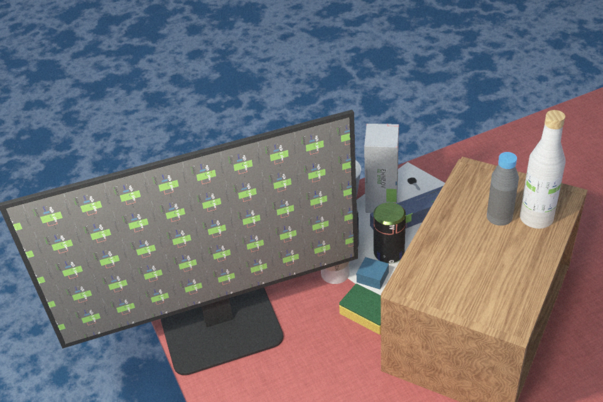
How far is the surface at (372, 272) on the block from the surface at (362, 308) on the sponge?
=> Roughly 0.1 m.
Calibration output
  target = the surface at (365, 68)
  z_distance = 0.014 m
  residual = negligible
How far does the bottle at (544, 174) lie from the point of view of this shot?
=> Roughly 1.35 m.
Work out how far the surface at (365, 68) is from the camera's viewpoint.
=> Roughly 3.34 m. The 0.014 m figure must have the wrong number or unit.
